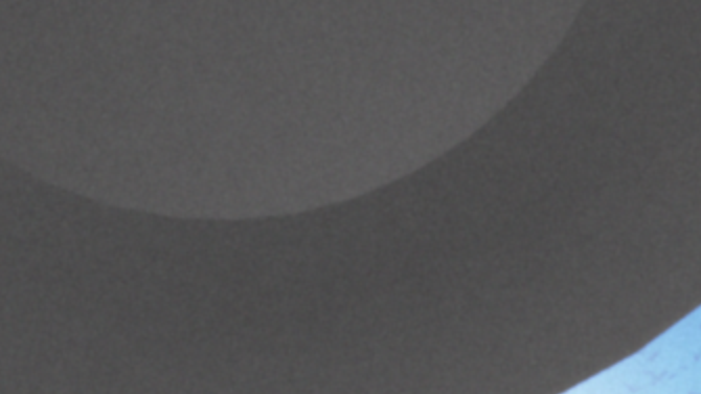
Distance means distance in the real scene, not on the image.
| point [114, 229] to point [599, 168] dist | 10 cm |
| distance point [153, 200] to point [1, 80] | 3.9 cm |
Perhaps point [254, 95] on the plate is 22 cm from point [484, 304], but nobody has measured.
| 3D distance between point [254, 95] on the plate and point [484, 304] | 6.6 cm |
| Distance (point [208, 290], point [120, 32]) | 5.9 cm |
